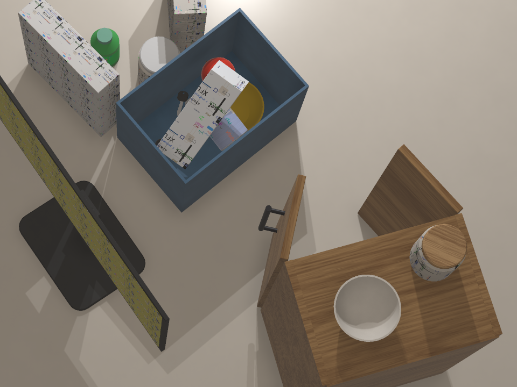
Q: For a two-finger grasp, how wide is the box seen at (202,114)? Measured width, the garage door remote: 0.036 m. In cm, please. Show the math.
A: Distance ≈ 269.6 cm
Edges: (186, 103), (216, 125)
Apparent size = √((216 − 186)² + (125 − 103)²) = 37 px
Focal length ≈ 1450 px
Real size = distance × apparent size / focal length = 269.6 × 37 / 1450 = 6.9 cm
